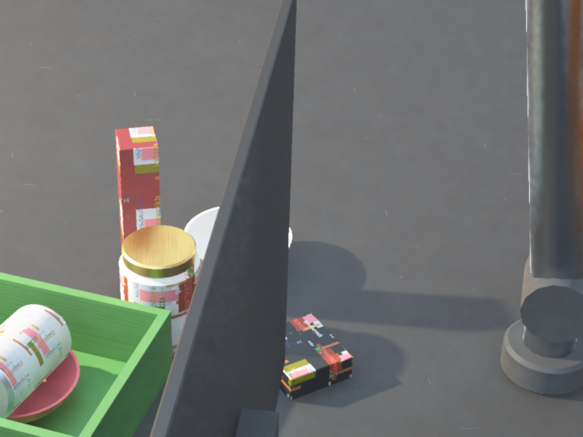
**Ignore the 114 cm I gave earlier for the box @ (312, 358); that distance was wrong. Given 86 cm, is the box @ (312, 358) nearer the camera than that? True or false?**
False.

